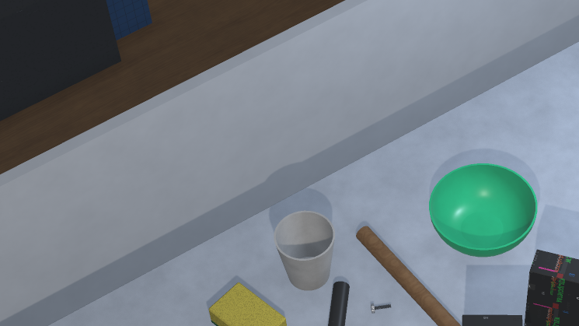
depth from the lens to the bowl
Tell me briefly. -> Its depth is about 2.32 m.
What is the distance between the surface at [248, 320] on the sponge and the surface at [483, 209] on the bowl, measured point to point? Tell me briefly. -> About 0.41 m.
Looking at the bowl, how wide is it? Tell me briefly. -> That'd be about 0.16 m.
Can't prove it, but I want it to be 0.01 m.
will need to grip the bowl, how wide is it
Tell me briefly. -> 0.16 m
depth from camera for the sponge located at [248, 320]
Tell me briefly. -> Depth: 2.2 m.
